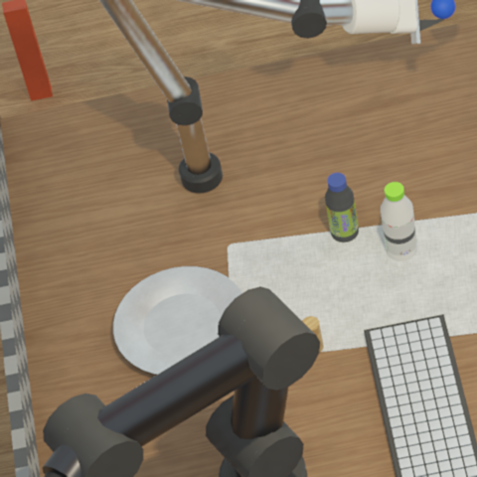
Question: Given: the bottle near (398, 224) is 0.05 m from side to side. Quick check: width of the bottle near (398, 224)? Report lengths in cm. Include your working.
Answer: Actual span ≈ 5.0 cm, as given
No estimate is needed, so the answer is 5.0 cm.
